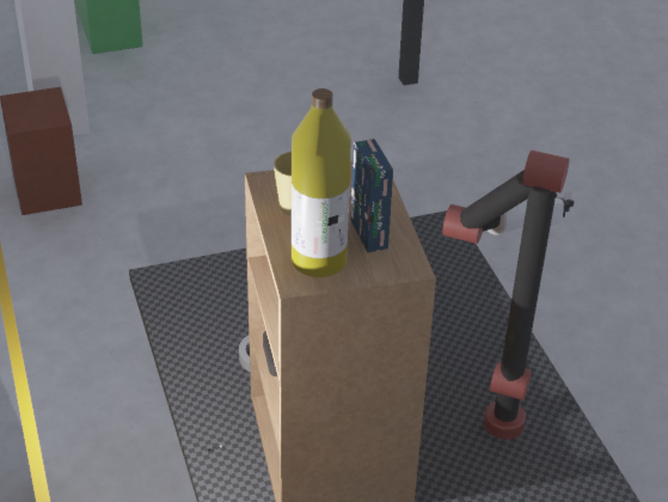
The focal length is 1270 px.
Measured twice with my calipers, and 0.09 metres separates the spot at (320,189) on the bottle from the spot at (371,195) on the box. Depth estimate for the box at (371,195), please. 1.55 metres
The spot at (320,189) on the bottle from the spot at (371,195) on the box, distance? 0.09 metres
